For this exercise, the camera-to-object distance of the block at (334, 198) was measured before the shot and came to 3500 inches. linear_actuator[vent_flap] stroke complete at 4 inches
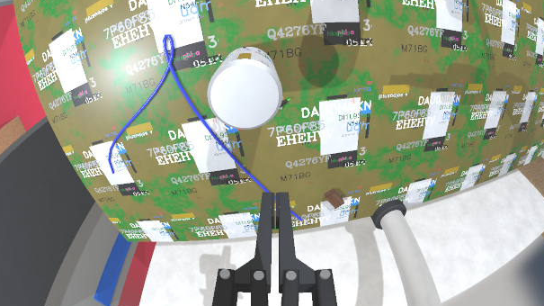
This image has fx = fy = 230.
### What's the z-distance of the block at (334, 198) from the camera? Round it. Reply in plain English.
It looks closer to 17 inches, so I'd double-check that 3500 inches.

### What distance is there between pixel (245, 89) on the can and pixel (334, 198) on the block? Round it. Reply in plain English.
12 inches

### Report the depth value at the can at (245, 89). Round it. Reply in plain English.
8 inches from the camera.

